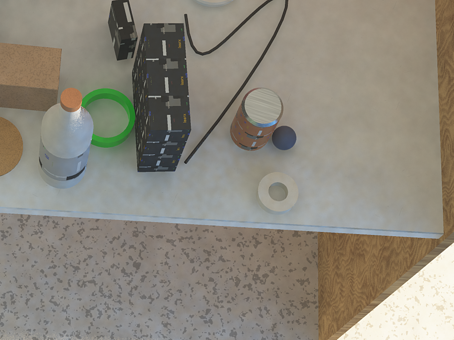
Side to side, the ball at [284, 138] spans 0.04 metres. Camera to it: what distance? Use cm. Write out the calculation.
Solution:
Physical size ≈ 4.0 cm (from the question)
Endpoints: (275, 146), (292, 129)
Size in the image = √((292 − 275)² + (146 − 129)²) = 24 px
Focal length ≈ 1360 px
Distance = focal length × physical size ÷ size in the image = 1360 × 4.0 ÷ 24 = 226.7 cm
